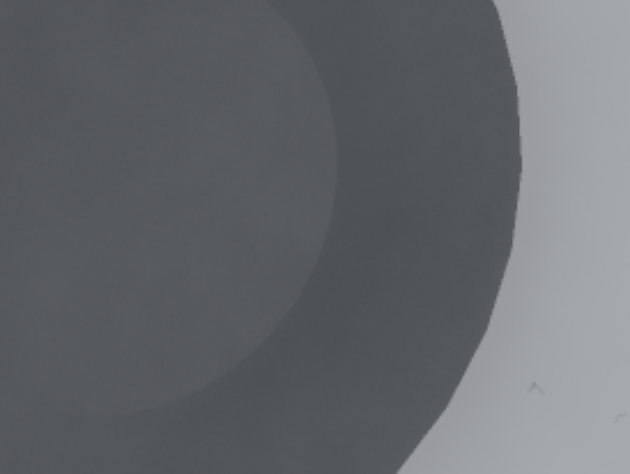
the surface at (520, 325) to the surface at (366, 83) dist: 0.072 metres
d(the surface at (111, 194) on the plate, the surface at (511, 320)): 0.11 metres
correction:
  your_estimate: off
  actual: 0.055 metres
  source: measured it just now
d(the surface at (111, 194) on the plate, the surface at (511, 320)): 0.055 metres
